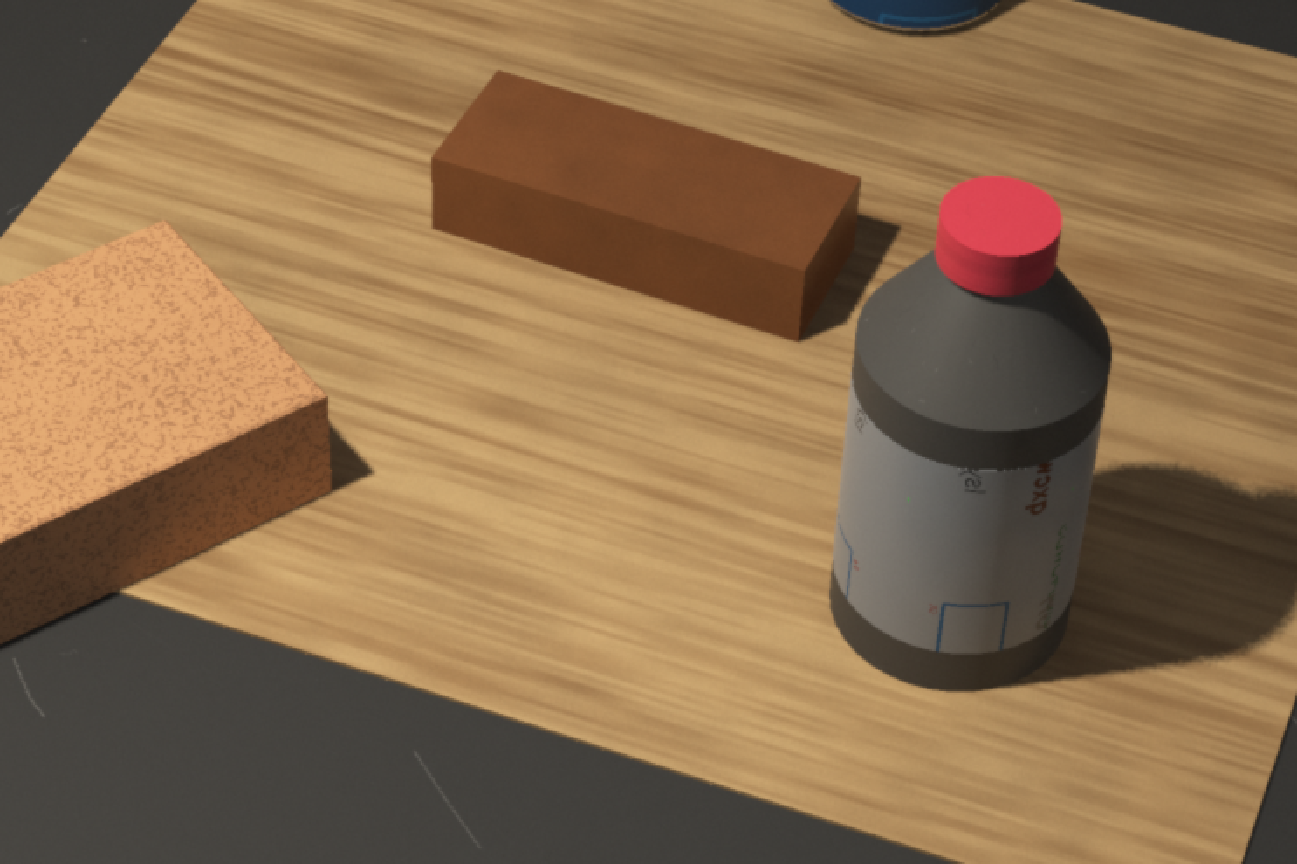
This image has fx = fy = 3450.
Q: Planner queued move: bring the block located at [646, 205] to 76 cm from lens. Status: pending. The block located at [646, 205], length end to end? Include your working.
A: Distance from the camera: about 102.2 cm
Opposite edges: (444, 140), (843, 264)
Apparent size = sqrt((843 - 444)^2 + (264 - 140)^2) = 418 px
Actual size = distance from the camera * apparent size / focal length = 102.2 * 418 / 3450 = 12.4 cm
